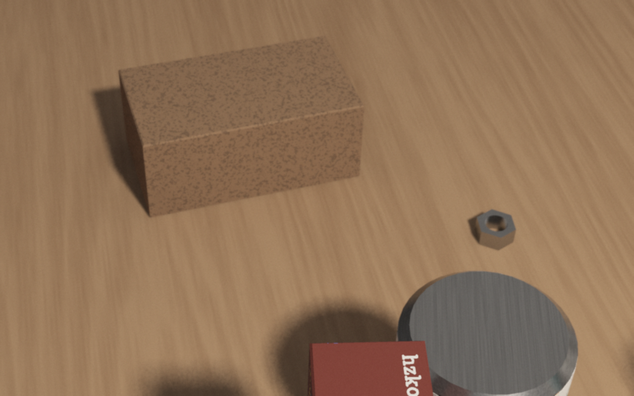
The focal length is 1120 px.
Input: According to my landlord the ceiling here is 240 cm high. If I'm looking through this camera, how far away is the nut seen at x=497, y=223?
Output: 61.4 cm.
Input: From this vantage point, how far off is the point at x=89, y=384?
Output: 53.3 cm.
